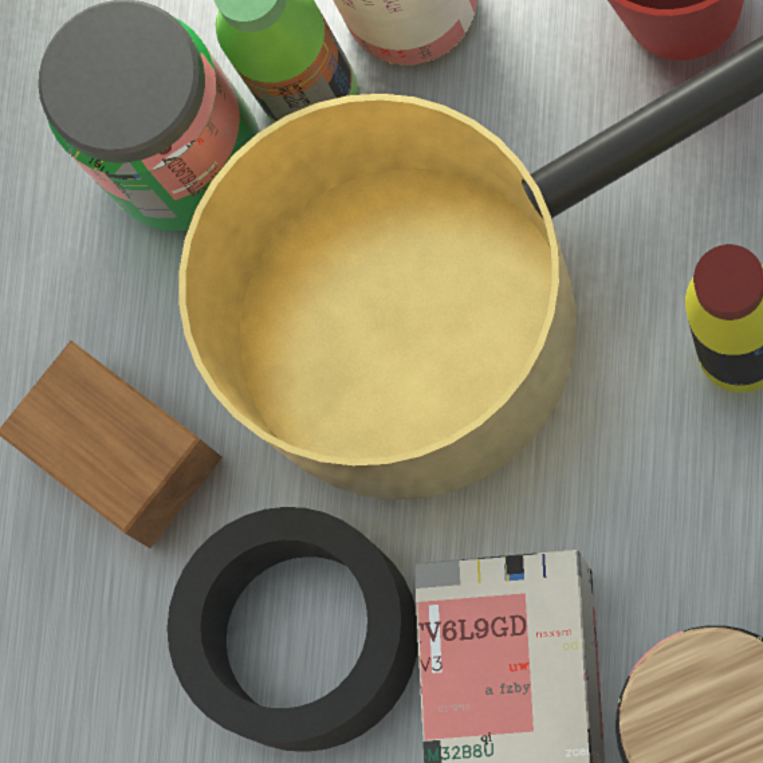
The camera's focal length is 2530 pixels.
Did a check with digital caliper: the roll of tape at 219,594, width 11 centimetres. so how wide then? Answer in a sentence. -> The width across the roll of tape at 219,594 works out to 11 centimetres.
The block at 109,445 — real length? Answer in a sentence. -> The longest visible dimension of the block at 109,445 is 9 centimetres.
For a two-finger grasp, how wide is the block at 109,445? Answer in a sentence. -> The width across the block at 109,445 works out to 5 centimetres.
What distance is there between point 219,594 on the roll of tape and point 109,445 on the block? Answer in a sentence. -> The direct distance between point 219,594 on the roll of tape and point 109,445 on the block works out to 8 centimetres.
